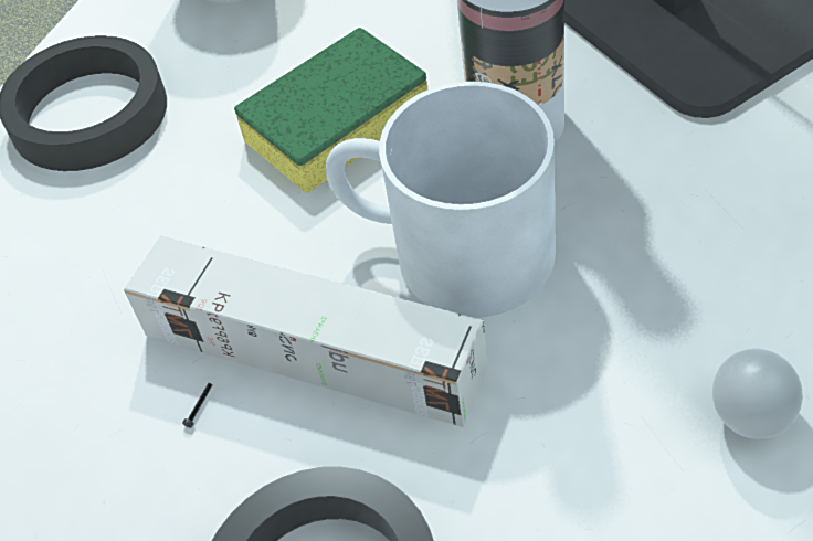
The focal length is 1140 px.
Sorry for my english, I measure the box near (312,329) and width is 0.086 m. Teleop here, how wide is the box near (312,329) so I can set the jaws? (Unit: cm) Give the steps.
Physical size ≈ 8.6 cm (from the question)
Answer: 8.6 cm
